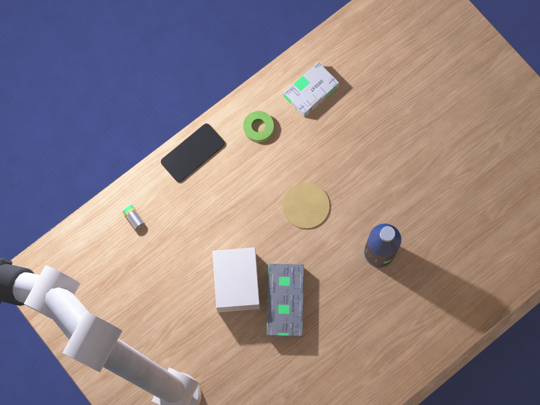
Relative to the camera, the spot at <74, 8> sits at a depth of 3.5 m.
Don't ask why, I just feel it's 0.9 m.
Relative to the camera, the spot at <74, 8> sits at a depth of 3.5 m.
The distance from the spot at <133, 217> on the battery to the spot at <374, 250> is 0.5 m.
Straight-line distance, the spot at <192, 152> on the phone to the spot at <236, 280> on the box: 0.3 m.
